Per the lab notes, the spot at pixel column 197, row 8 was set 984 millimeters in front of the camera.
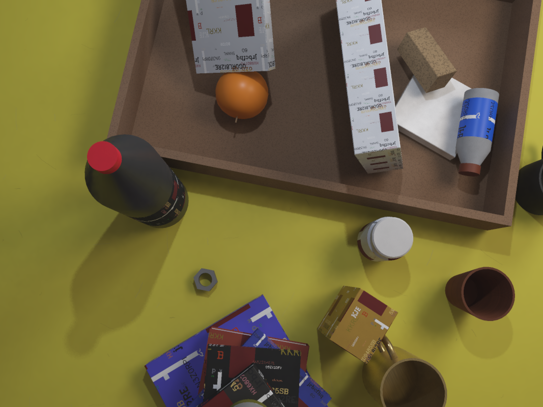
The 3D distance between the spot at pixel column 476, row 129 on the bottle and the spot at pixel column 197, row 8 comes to 605 millimeters.
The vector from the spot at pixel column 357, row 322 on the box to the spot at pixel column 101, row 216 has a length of 577 millimeters.
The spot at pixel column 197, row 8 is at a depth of 984 millimeters.
